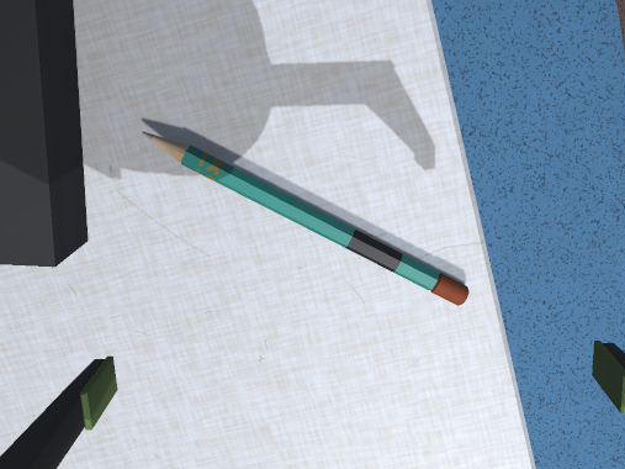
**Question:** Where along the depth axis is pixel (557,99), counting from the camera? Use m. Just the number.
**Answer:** 1.006

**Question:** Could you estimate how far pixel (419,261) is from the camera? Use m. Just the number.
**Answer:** 0.266

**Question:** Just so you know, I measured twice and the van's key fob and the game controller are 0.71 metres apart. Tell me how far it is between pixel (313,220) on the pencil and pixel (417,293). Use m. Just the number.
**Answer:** 0.052

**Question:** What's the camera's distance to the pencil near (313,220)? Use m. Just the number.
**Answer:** 0.255

